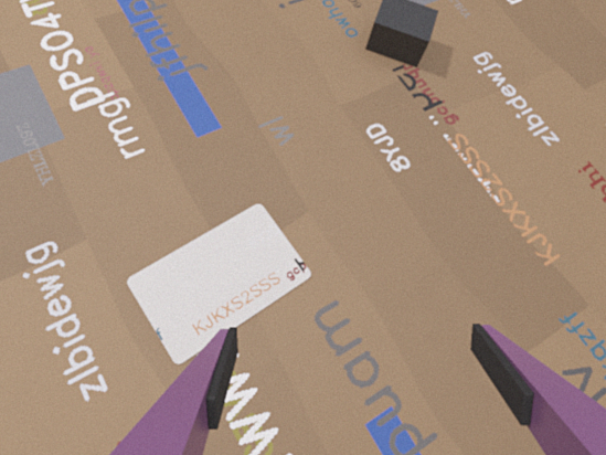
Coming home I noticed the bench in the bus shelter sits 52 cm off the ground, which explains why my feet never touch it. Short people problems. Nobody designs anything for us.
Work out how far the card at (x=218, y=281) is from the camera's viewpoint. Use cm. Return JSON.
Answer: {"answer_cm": 26}
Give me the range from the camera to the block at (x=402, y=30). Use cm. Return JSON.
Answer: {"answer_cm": 31}
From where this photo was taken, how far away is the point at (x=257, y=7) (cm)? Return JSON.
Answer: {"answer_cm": 34}
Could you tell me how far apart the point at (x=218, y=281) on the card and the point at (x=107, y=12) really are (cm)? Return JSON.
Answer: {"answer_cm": 21}
